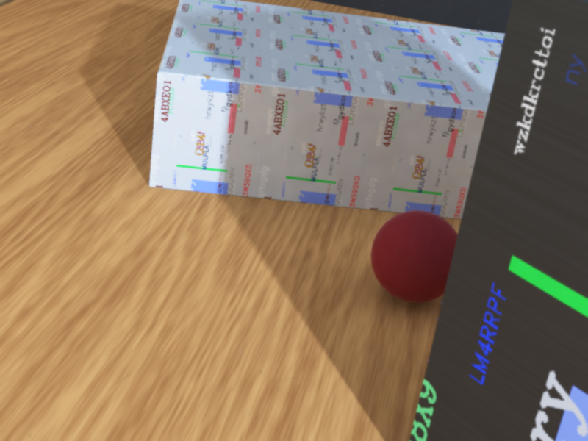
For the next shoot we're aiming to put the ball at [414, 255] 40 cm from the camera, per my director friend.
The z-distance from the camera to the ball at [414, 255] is 39 cm.
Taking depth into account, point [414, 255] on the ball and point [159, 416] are 13 cm apart.
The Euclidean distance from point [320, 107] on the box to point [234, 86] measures 4 cm.
